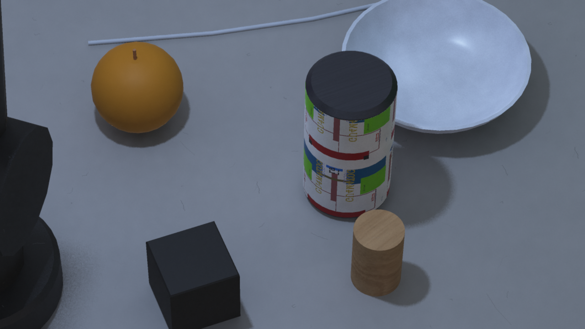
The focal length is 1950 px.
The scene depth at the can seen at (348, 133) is 138 cm.
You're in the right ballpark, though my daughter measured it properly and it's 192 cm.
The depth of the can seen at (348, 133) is 192 cm.
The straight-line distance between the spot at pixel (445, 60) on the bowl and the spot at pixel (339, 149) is 28 cm.
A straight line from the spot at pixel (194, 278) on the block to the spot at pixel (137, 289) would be 10 cm long.
